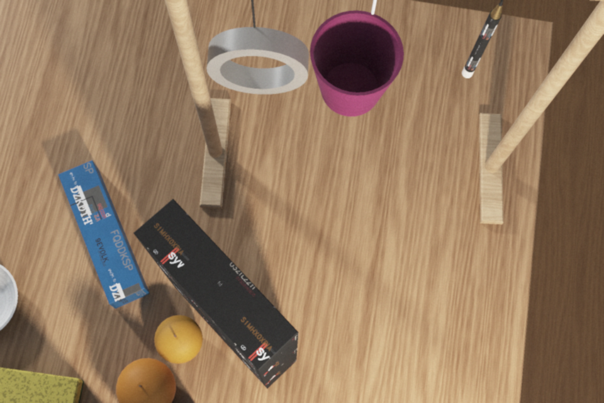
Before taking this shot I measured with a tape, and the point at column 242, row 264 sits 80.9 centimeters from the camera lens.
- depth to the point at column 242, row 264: 80.9 centimeters
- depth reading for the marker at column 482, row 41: 57 centimeters
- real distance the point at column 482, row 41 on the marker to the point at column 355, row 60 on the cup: 9.4 centimeters
